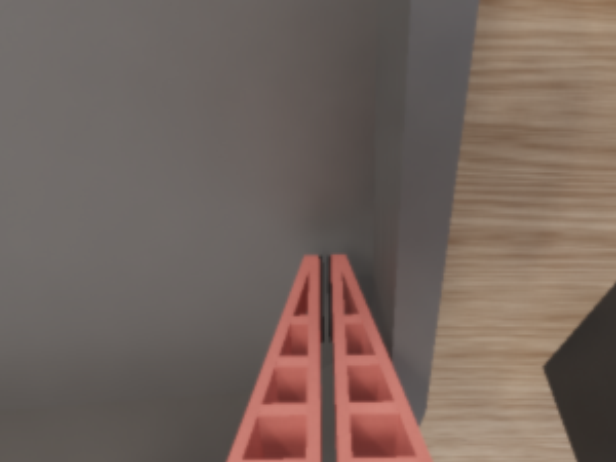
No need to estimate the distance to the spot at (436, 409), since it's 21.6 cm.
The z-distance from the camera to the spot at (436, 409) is 21.6 cm.
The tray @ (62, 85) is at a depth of 11.8 cm.
